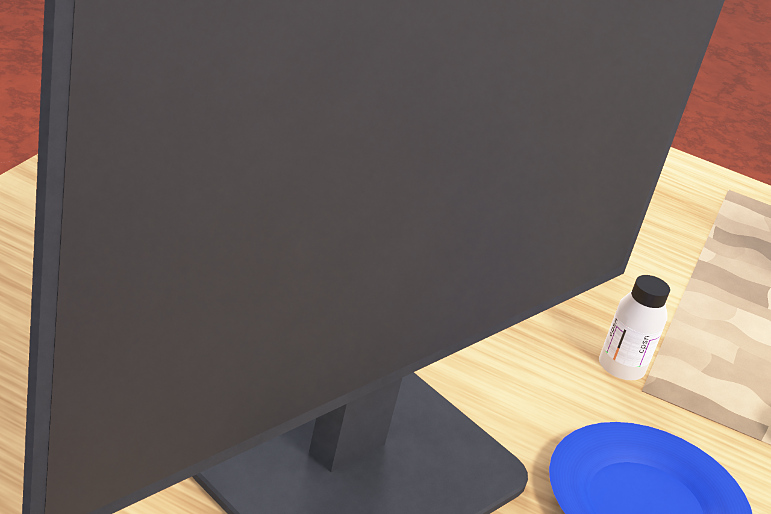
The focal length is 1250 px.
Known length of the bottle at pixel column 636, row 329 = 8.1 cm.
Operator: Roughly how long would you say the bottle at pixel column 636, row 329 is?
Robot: I'll go with the given 8.1 cm.
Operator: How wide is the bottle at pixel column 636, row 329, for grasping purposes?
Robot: 3.6 cm wide.
